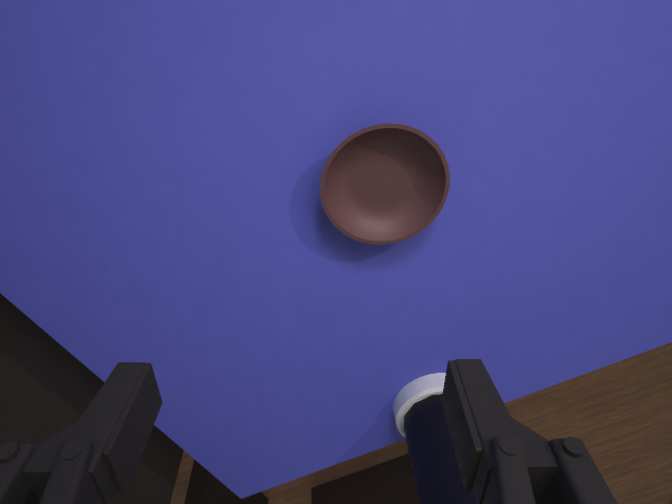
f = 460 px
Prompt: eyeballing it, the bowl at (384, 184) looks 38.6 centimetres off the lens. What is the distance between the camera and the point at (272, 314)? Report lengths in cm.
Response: 40.1

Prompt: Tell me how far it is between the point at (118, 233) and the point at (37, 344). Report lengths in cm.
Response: 28

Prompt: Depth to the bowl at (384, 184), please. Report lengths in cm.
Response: 33.7

